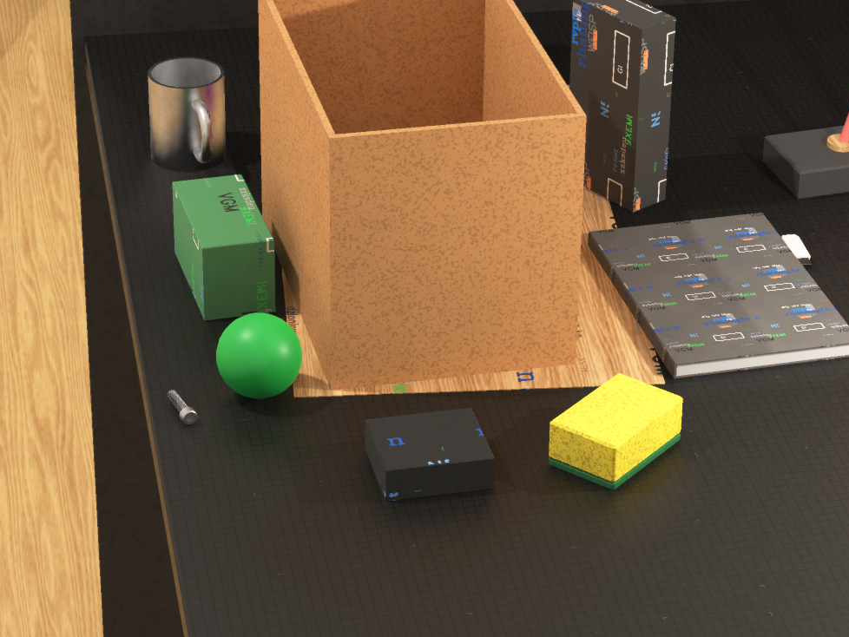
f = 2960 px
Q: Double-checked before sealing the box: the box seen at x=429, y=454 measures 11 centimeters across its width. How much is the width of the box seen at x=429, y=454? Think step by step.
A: True span ≈ 11.0 cm (your figure)
No estimate is needed, so the answer is 11.0 cm.
